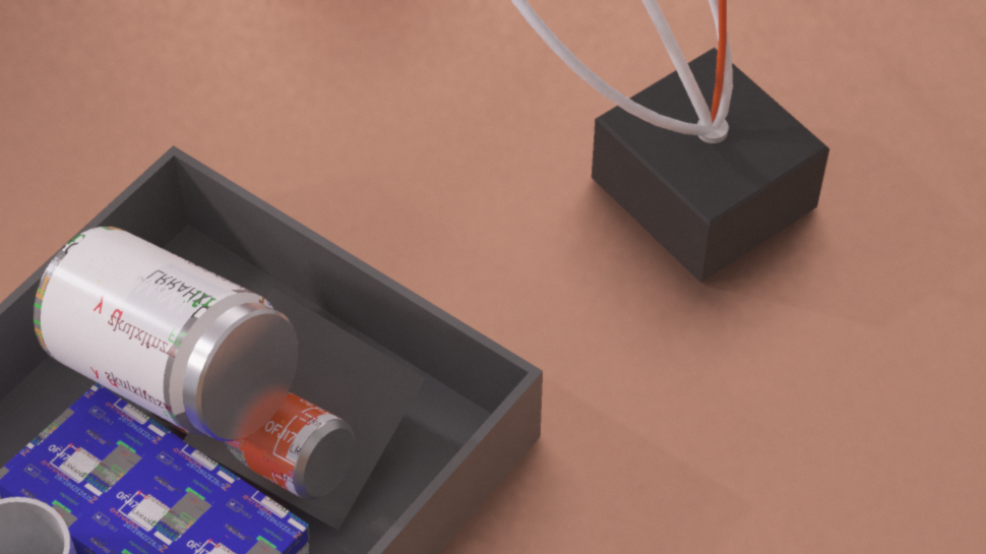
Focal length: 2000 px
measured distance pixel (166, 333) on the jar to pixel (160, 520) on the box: 0.12 metres.
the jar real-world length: 0.16 metres.
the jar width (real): 0.09 metres.
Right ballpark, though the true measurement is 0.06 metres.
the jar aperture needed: 0.06 metres.
